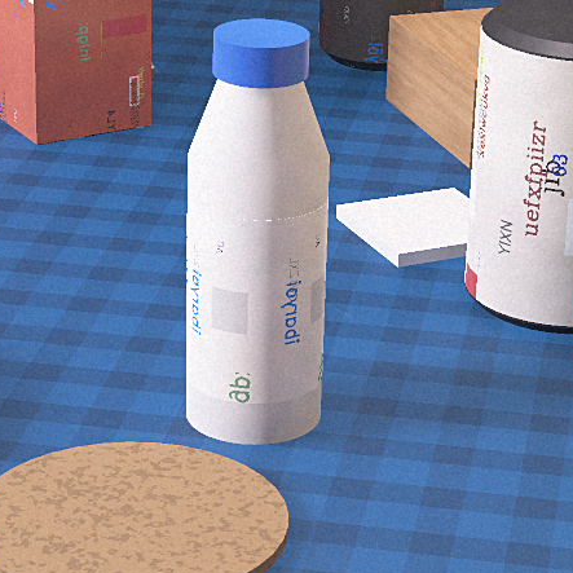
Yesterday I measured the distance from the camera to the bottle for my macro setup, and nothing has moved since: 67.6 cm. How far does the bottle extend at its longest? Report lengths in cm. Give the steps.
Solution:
Distance ≈ 67.6 cm (your figure)
Endpoints: (255, 444), (260, 20)
Apparent size = √((260 − 255)² + (444 − 20)²) = 424 px
Focal length ≈ 2250 px
Physical size = distance × apparent size / focal length = 67.6 × 424 / 2250 = 12.7 cm
